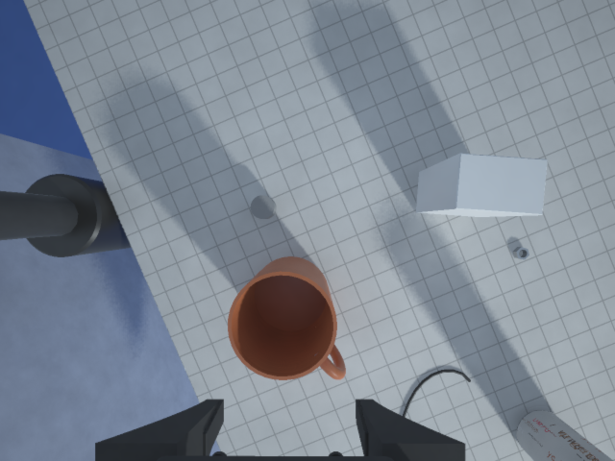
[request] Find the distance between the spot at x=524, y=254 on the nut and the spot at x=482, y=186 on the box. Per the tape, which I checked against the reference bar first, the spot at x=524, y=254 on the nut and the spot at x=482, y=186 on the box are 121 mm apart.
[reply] That's given as 121 mm.
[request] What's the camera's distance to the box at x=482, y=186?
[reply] Depth: 200 mm.
